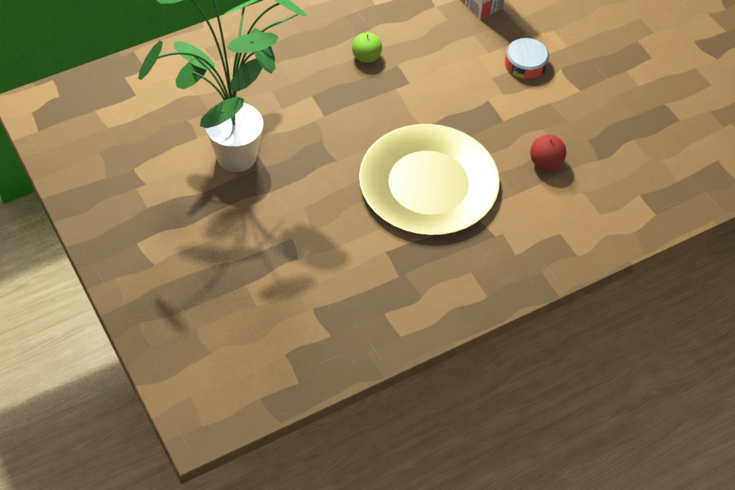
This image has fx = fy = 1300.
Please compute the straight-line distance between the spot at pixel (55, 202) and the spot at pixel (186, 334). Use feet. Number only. 1.2
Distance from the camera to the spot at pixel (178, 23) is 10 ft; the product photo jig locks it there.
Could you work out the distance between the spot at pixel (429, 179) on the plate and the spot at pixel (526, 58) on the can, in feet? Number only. 1.1
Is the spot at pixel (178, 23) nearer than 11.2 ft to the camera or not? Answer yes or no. yes
